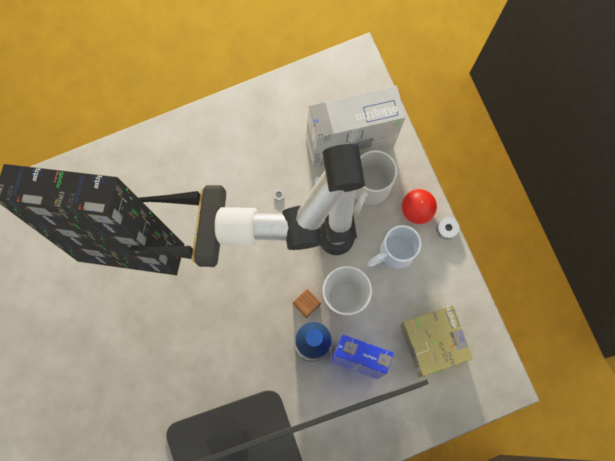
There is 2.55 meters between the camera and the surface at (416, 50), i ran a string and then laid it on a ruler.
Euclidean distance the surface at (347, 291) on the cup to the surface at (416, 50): 0.91 meters
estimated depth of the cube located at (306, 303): 1.8 meters
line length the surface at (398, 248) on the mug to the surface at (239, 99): 0.38 meters
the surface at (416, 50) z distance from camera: 2.55 meters
